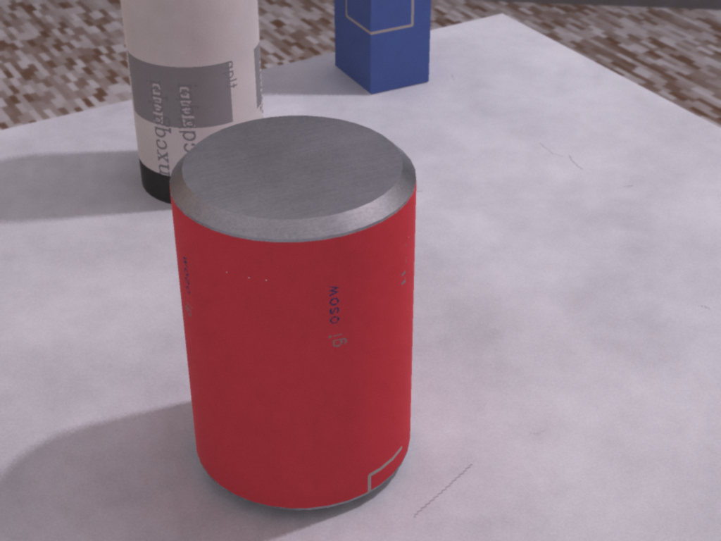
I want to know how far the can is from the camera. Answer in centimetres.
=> Looks like 34.3cm.
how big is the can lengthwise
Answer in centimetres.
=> 12.6cm end to end.
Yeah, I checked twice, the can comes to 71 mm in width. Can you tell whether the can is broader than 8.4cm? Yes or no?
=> no
